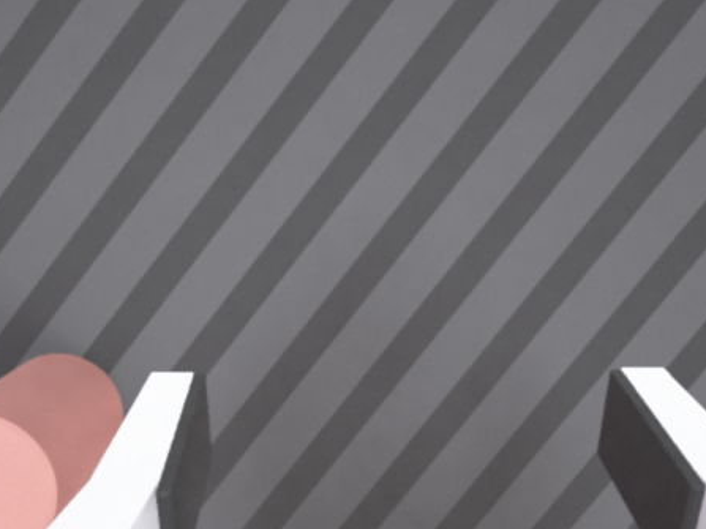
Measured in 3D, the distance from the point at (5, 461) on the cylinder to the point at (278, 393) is 8.5 centimeters.
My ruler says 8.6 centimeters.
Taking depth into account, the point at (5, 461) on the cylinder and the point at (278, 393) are 8.6 centimeters apart.
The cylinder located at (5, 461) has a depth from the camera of 17.3 centimeters.
